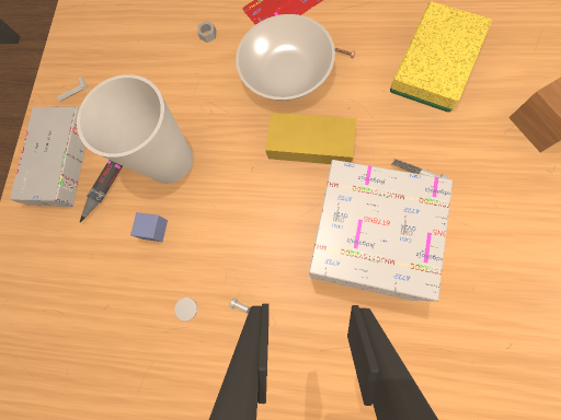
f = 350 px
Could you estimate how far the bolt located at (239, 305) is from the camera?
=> 325 mm.
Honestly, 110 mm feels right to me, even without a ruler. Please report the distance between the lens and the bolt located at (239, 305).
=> Roughly 325 mm from the viewpoint.
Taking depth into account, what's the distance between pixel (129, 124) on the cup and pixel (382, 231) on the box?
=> approx 257 mm
